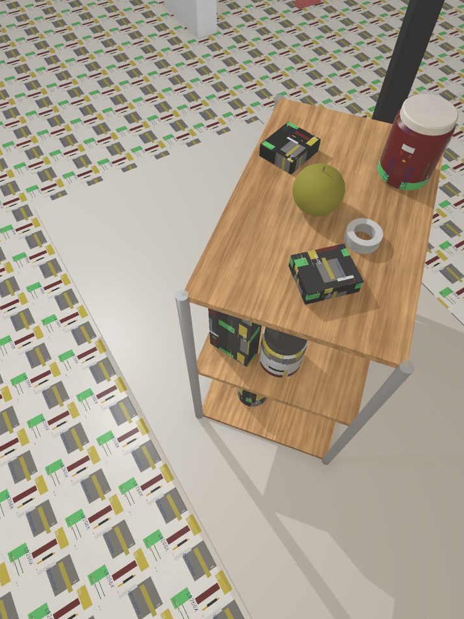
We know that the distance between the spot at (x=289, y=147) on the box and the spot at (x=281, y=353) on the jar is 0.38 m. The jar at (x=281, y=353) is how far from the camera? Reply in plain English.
Depth: 0.848 m.
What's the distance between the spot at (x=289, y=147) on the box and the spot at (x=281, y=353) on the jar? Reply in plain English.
Straight line: 0.38 m.
